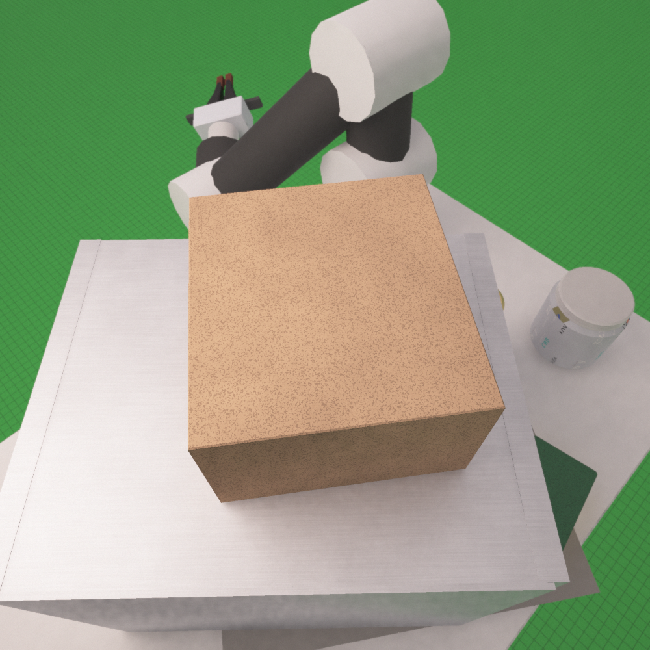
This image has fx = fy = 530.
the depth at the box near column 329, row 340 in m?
0.269 m
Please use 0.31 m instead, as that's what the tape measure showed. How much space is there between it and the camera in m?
0.31 m
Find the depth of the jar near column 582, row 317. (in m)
0.656 m
